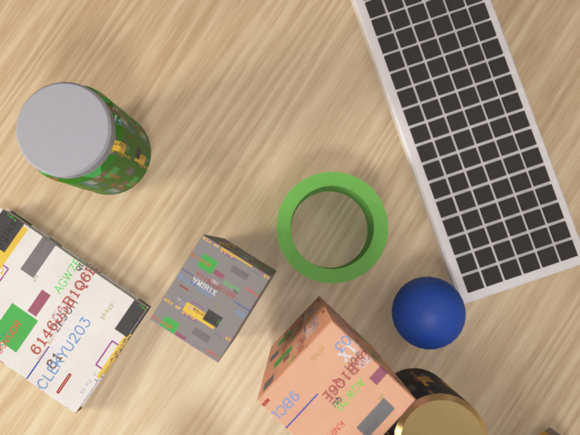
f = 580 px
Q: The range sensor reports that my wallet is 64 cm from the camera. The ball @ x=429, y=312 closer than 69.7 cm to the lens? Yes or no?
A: yes
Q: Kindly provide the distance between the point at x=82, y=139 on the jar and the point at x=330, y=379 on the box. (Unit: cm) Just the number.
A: 26.9
